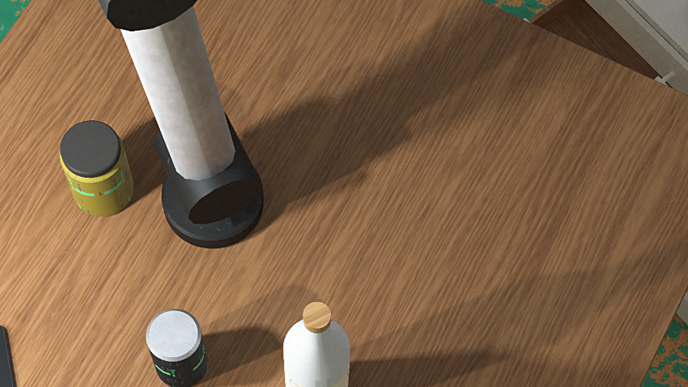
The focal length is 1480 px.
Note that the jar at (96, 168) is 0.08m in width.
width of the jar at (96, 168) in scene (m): 0.08
